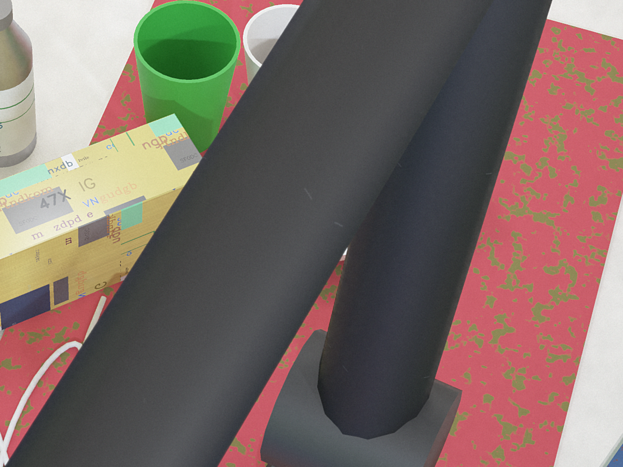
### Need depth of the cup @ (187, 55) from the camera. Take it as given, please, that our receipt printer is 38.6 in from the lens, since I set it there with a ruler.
Maybe 63 in.

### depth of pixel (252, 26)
Around 62.5 in.

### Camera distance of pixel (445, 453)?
58.2 in or so.

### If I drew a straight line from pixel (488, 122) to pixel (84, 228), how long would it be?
About 18.2 in apart.

